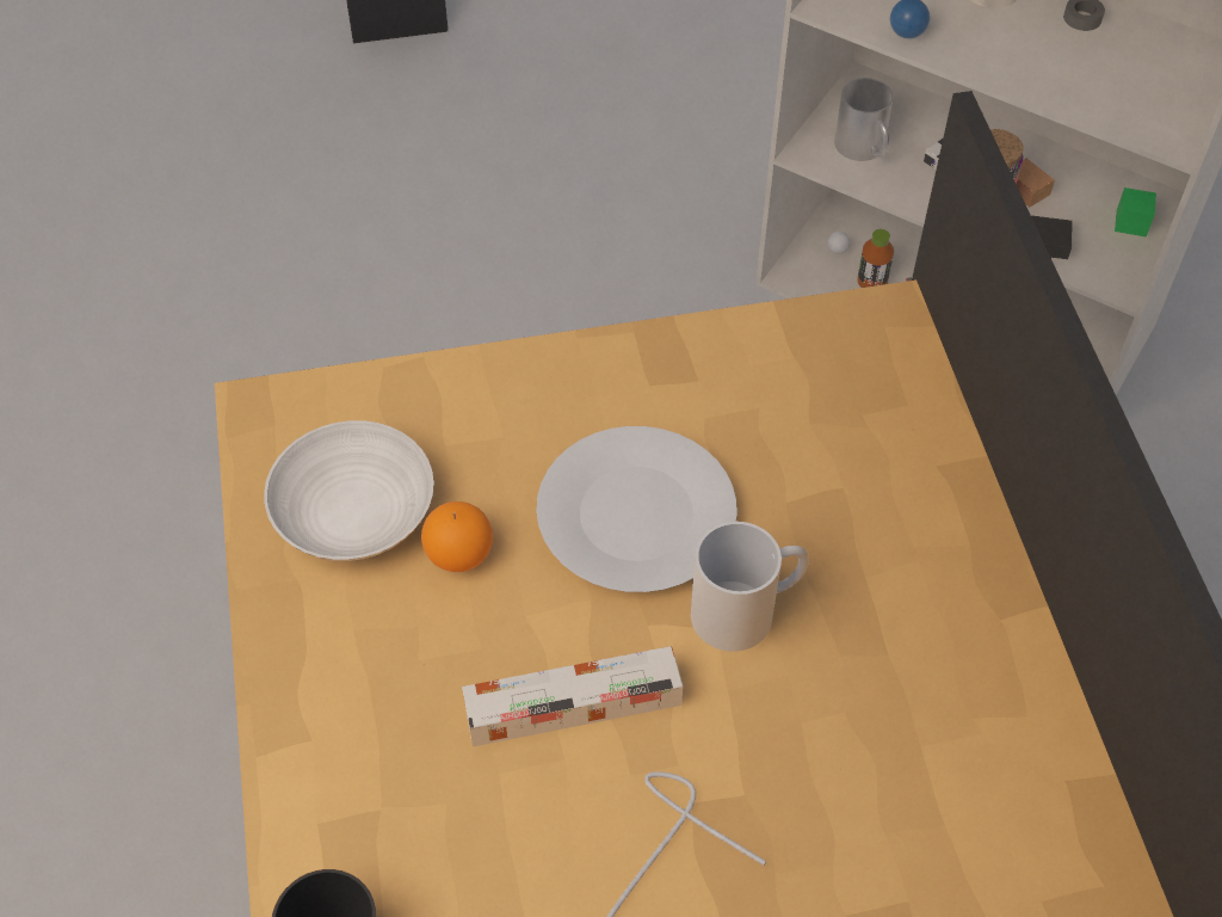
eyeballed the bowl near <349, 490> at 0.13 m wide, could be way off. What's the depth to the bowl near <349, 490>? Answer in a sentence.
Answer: The distance between the lens and the bowl near <349, 490> is 1.72 m.
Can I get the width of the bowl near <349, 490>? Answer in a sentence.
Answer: The width of the bowl near <349, 490> is 0.17 m.
